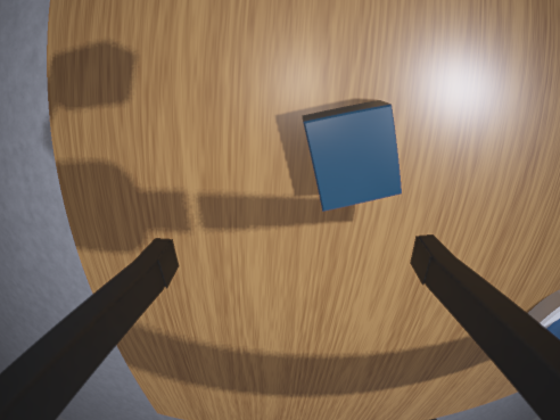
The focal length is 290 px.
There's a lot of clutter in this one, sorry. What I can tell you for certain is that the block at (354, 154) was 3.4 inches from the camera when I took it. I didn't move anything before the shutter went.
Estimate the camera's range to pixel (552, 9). 2.5 inches
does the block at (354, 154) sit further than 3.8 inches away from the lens No
